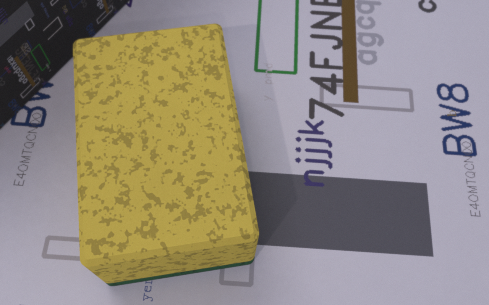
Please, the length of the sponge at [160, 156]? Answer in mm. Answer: approx. 99 millimeters
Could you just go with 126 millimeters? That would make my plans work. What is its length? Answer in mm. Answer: approx. 99 millimeters
